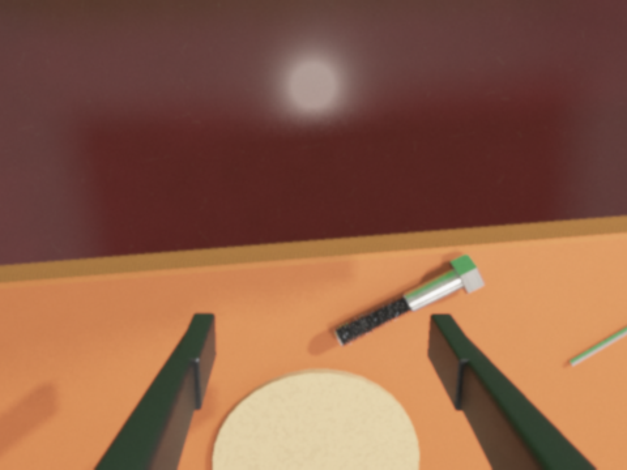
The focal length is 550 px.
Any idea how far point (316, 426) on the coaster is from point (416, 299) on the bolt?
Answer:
Around 8.1 cm.
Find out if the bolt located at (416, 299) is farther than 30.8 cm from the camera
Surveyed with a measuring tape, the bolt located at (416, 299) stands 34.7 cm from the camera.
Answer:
Yes.
